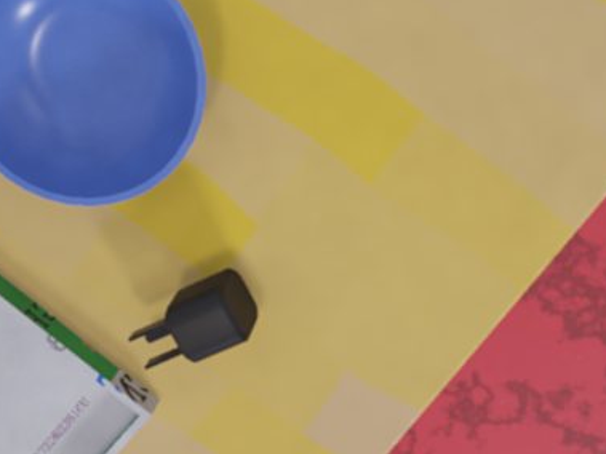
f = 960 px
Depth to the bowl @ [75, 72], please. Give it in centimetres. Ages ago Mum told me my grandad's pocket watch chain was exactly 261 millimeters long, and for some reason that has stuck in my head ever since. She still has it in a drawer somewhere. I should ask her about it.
35.5
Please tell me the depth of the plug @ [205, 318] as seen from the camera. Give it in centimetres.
35.3
